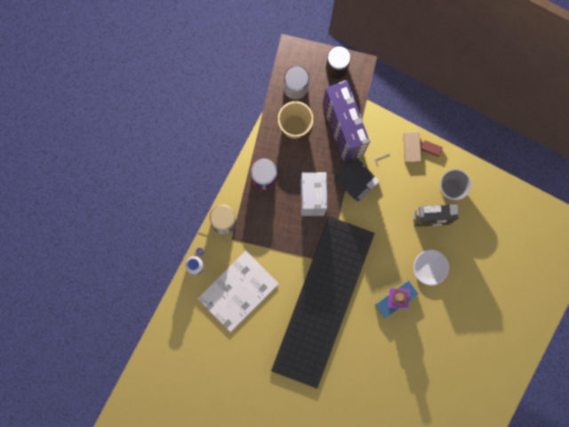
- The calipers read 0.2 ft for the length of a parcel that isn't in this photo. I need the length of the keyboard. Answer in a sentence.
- The longest visible dimension of the keyboard is 1.4 ft.
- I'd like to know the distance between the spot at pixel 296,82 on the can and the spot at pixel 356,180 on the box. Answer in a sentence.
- The direct distance between the spot at pixel 296,82 on the can and the spot at pixel 356,180 on the box works out to 1 ft.
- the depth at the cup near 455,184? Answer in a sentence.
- The camera is separated from the cup near 455,184 by 11.6 ft.
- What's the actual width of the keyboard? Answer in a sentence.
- The keyboard measures 0.4 ft across.
